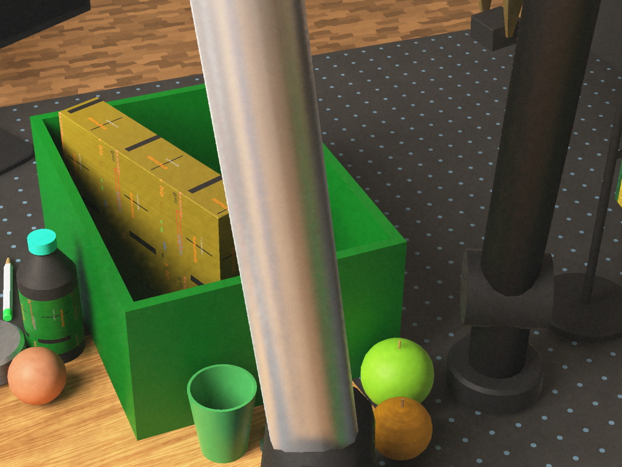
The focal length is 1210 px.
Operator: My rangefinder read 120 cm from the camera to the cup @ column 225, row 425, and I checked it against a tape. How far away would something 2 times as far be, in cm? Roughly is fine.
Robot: 240 cm
